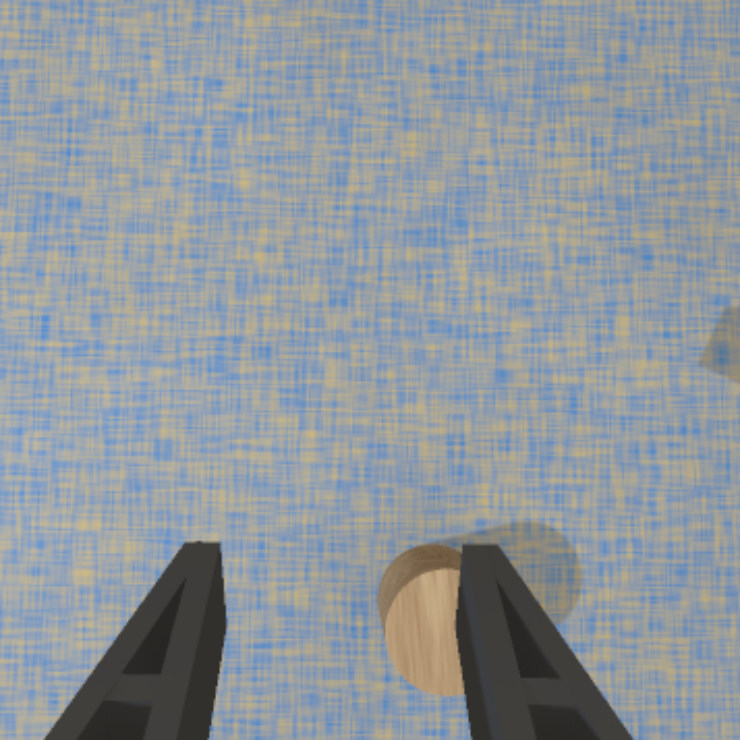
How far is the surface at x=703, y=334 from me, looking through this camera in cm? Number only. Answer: 24.4
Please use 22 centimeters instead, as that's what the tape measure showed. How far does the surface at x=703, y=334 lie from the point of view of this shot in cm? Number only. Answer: 22
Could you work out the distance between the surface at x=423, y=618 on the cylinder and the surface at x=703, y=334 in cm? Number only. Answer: 10.9
